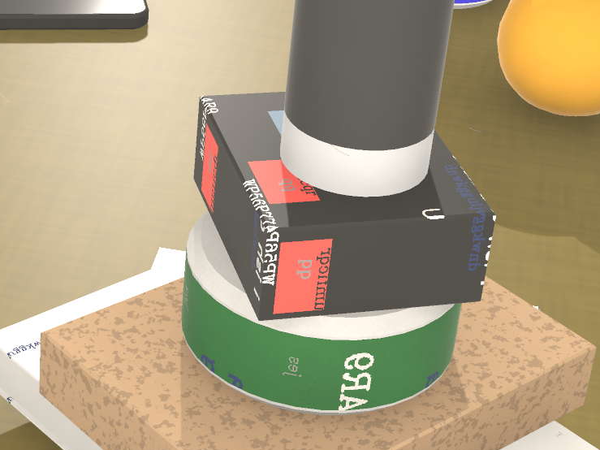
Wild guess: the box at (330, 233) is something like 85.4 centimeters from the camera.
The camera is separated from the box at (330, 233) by 47.5 centimeters.
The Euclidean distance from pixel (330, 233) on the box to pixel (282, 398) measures 5.7 centimeters.
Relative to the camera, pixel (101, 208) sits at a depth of 69.8 centimeters.
